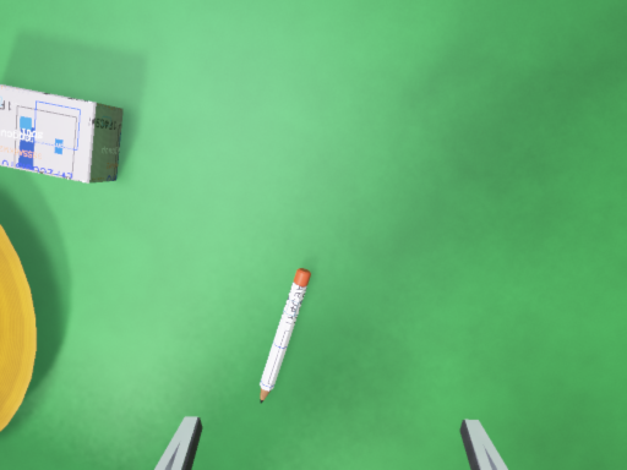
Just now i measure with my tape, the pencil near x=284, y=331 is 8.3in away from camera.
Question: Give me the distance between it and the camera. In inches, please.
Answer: 8.3

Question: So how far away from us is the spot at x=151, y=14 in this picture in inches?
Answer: 7.7

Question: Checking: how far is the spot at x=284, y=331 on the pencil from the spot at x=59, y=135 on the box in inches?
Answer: 5.4

